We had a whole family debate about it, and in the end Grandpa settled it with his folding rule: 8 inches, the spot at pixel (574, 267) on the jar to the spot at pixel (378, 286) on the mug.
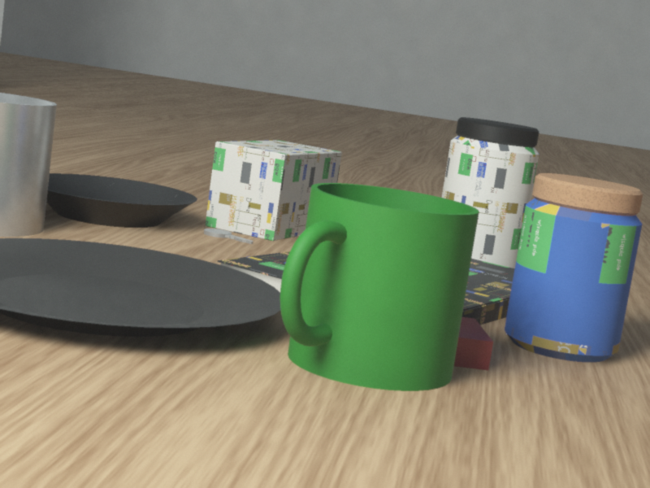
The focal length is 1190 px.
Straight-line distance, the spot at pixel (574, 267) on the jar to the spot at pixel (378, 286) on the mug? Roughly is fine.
8 inches.

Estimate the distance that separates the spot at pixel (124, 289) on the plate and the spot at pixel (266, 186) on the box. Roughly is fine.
14 inches.

